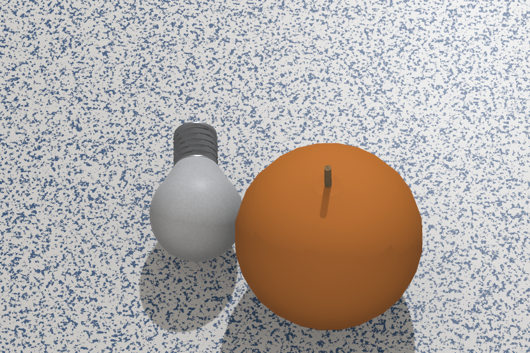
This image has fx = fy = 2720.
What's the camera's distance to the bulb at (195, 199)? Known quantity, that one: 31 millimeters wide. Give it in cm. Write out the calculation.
Actual size = 3.1 cm, as given
Opposite edges: (159, 185), (241, 199)
Size in the image = √((241 - 159)² + (199 - 185)²) = 83 px
Depth = focal length × actual size / size in the image = 2720 × 3.1 / 83 = 101.6 cm
